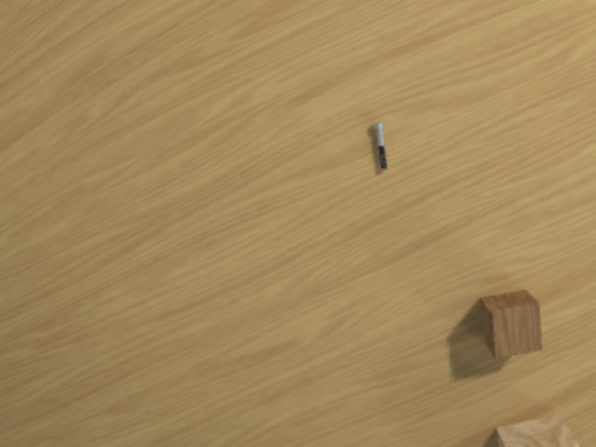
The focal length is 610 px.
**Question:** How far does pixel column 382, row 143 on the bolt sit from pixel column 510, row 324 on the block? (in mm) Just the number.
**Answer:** 119

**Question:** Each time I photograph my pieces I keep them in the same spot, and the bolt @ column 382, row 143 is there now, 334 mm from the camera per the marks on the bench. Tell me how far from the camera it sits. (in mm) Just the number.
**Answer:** 334

